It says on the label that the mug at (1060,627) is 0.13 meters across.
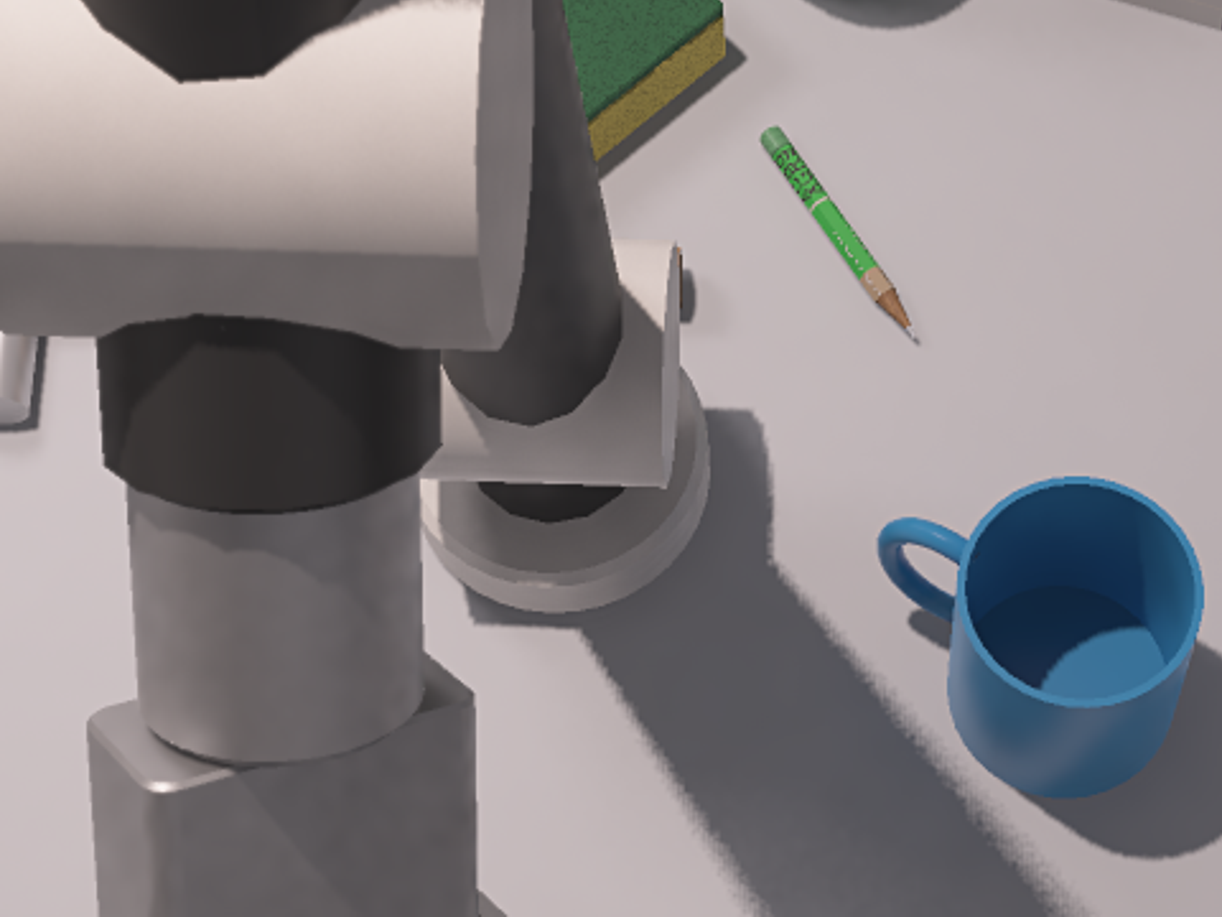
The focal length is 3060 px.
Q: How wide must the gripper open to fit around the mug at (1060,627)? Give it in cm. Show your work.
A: Real span ≈ 13.0 cm (your figure)
There's nothing to calculate: the width is 13.0 cm.
